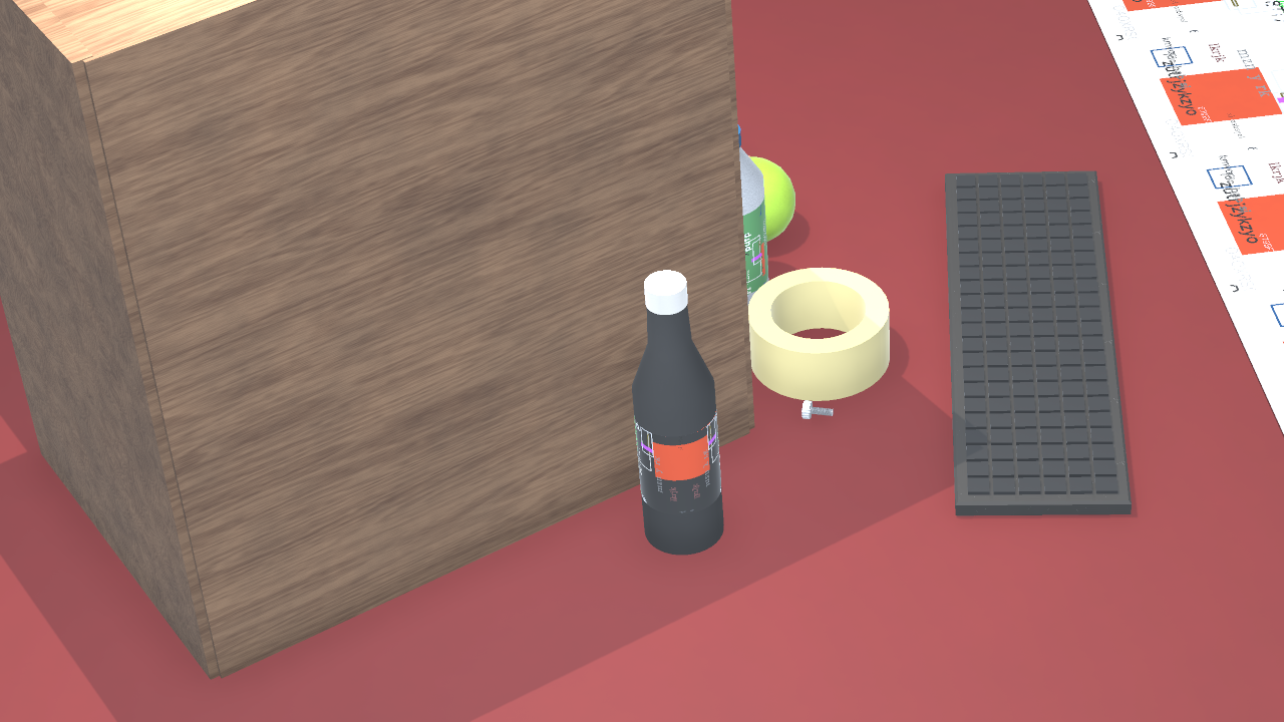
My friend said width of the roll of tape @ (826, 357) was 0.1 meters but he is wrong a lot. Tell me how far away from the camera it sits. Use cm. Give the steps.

Real span ≈ 11.0 cm
Edges: (749, 334), (889, 334)
Apparent span = 889 − 749 = 140 px
Focal length ≈ 2850 px
Distance = focal length × real span / apparent span = 2850 × 11.0 / 140 = 223.9 cm
